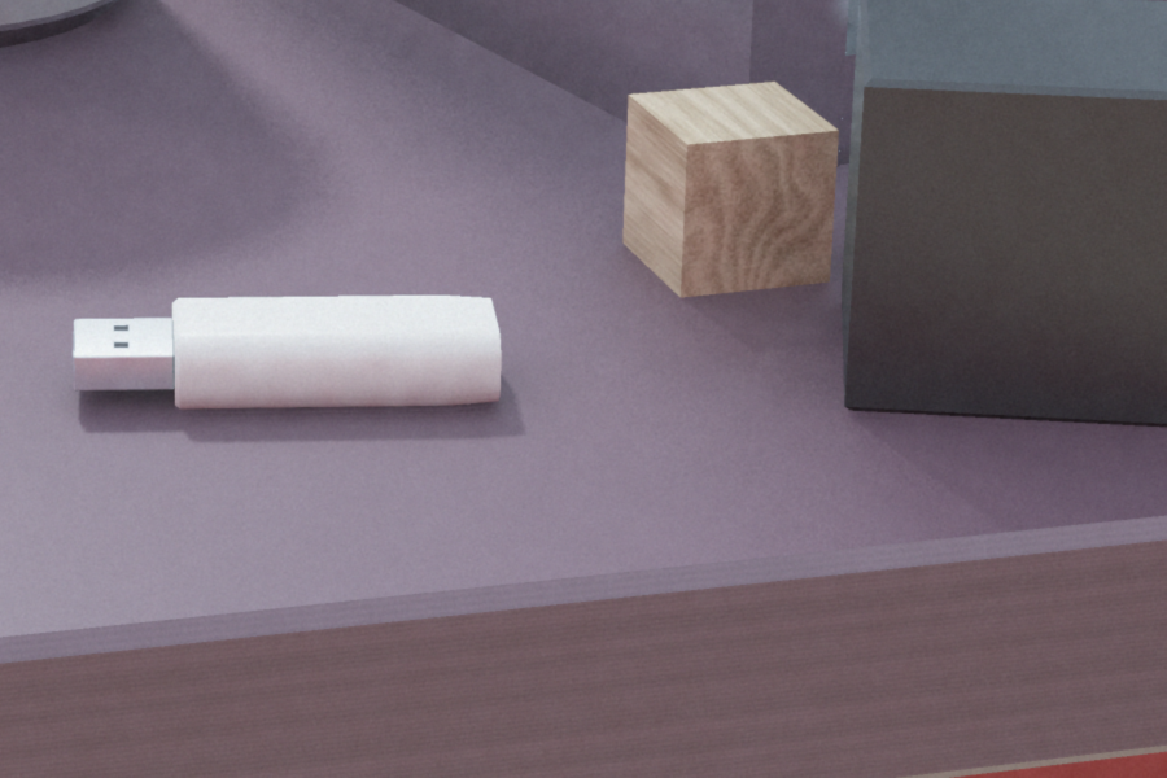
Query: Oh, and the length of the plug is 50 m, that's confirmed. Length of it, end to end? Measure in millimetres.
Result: That 50 m doesn't fit this picture. I'd estimate 50 millimetres.
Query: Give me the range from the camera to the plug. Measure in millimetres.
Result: Estimated at 435 millimetres.
